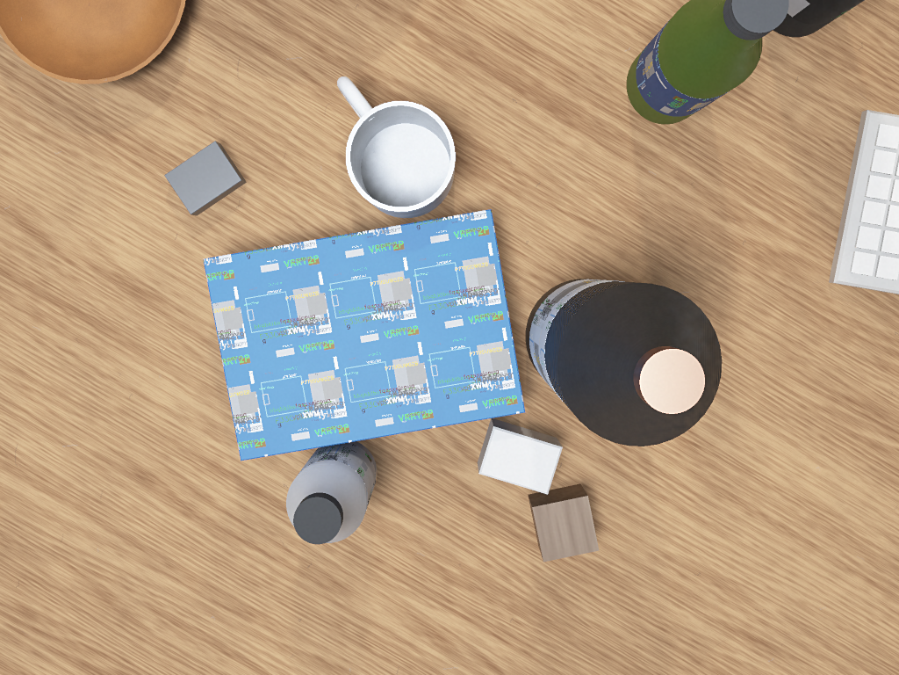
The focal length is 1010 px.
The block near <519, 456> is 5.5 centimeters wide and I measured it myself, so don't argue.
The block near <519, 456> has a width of 5.5 centimeters.
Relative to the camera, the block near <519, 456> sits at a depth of 73.5 centimeters.
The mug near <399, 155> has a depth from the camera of 76.1 centimeters.
